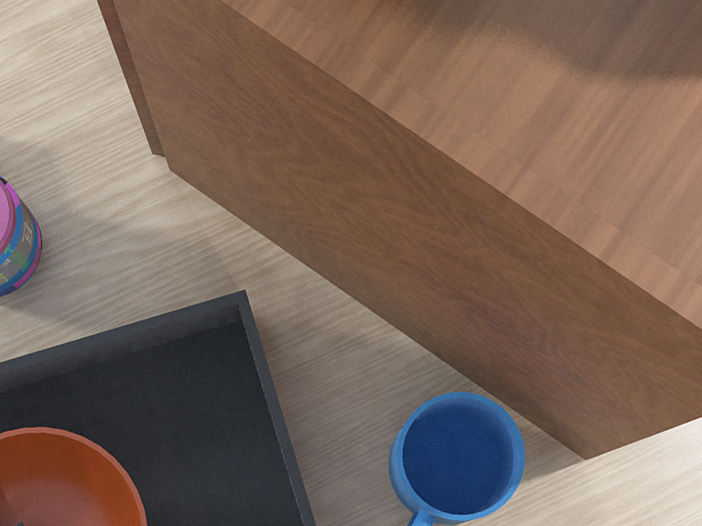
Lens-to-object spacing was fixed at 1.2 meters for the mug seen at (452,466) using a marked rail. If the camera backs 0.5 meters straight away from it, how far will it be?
1.7 meters.
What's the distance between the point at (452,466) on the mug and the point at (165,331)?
About 0.21 meters.
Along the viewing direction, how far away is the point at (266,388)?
About 1.125 meters.
